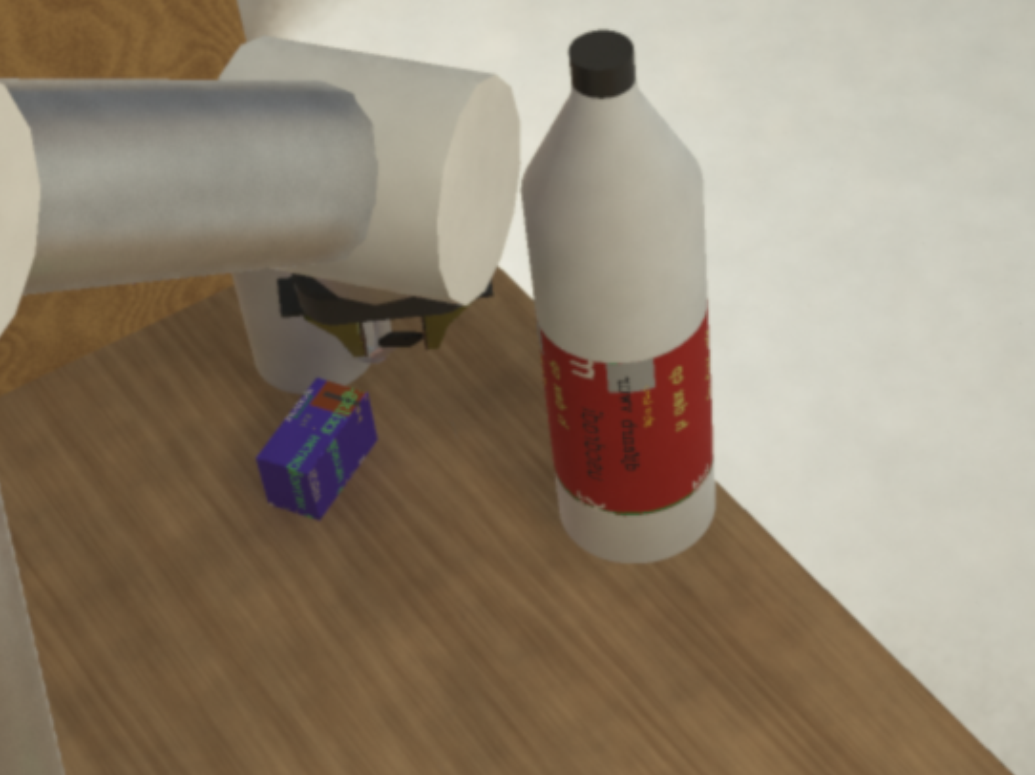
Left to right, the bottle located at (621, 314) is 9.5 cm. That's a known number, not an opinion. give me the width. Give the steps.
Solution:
True size ≈ 9.5 cm (given)
No estimate is needed, so the answer is 9.5 cm.
